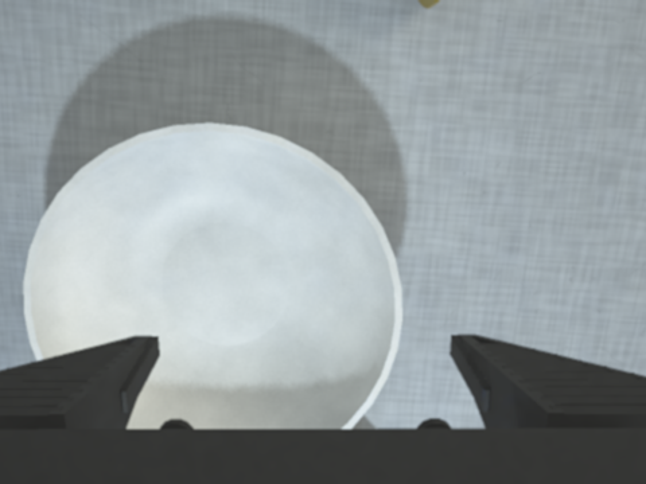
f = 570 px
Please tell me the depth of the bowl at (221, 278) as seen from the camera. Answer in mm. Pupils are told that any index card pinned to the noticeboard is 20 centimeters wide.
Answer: roughly 276 mm
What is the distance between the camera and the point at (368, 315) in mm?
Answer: roughly 263 mm
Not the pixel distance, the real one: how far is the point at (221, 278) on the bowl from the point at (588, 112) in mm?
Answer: roughly 190 mm
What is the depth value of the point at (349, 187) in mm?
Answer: roughly 227 mm
